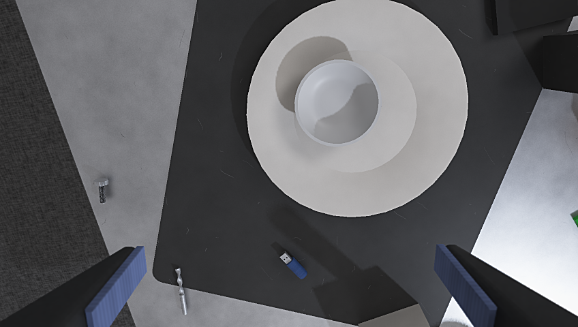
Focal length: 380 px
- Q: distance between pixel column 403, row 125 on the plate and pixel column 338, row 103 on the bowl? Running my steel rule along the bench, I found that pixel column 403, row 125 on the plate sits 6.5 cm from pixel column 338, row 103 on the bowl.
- 6.5 cm
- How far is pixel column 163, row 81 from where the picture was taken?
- 34.8 cm
